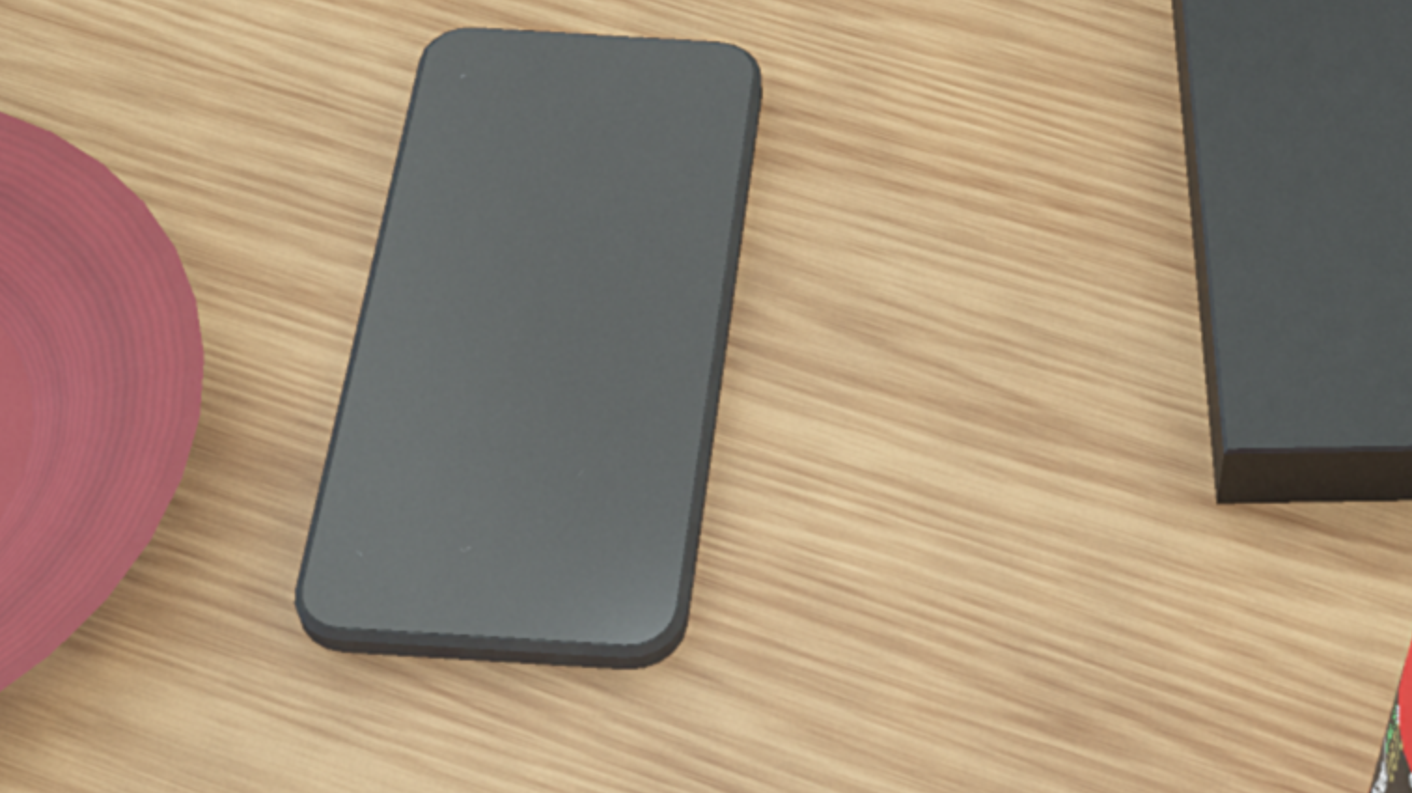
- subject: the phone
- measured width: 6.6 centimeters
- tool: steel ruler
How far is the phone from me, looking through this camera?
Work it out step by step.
True span: about 6.6 cm (as stated)
Edges: (359, 322), (723, 374)
Span in pixels = sqrt((723 - 359)^2 + (374 - 322)^2) = 368 px
Focal length: about 2850 px
Distance = focal length * true span / span in pixels = 2850 * 6.6 / 368 = 51.1 cm
